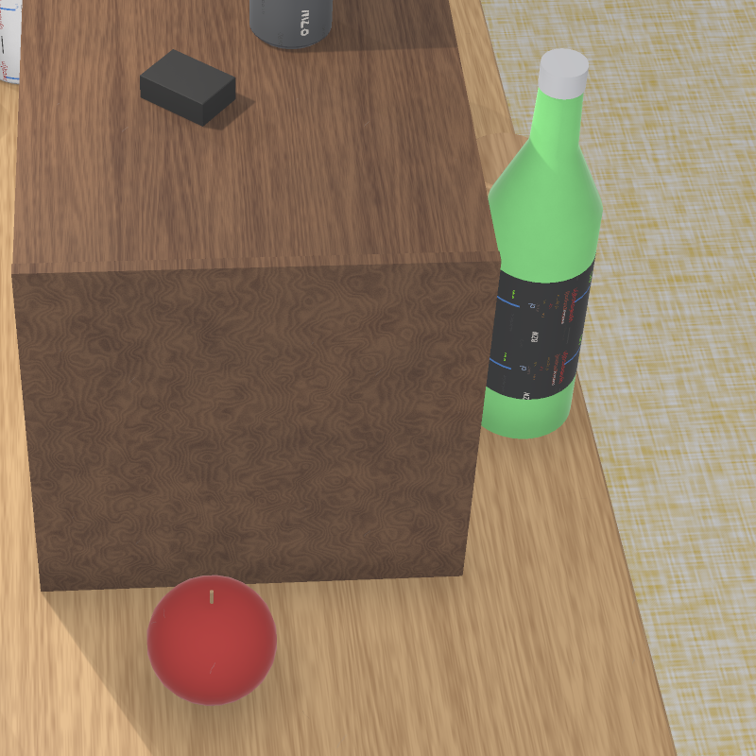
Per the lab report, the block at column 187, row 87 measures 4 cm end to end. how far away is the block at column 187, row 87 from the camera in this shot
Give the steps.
Physical span = 4.0 cm (given)
Edge pixels: (148, 69), (227, 105)
Span in the image = √((227 - 148)² + (105 - 69)²) = 87 px
Focal length ≈ 2170 px
Depth = focal length · physical span / span in the image = 2170 · 4.0 / 87 = 99.8 cm
